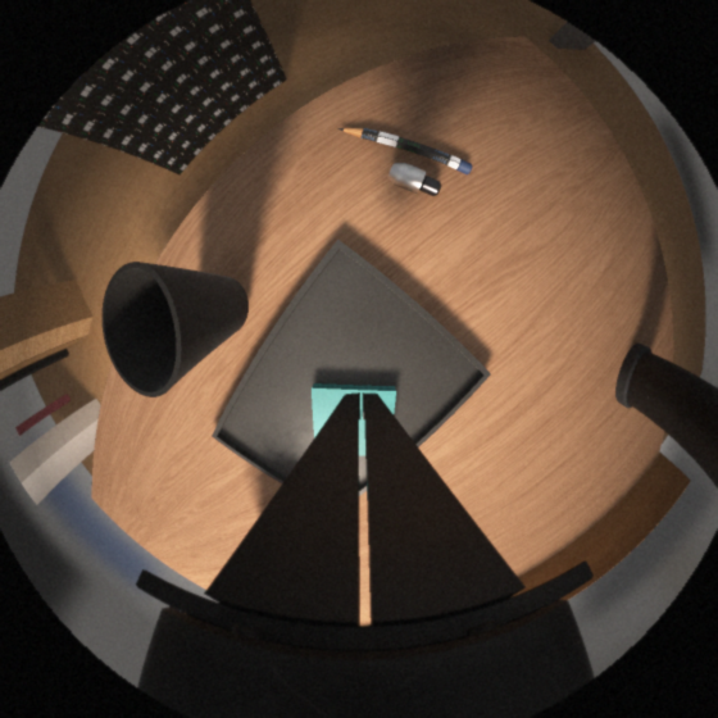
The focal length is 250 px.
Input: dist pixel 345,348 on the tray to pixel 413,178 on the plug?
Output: 13.2 centimeters
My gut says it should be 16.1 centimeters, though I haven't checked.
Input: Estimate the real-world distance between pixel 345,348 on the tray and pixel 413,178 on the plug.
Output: 13.2 centimeters
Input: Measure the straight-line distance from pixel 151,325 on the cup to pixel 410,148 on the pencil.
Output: 22.1 centimeters
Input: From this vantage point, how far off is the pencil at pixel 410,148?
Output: 13.1 centimeters
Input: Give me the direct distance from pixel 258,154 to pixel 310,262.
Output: 10.8 centimeters
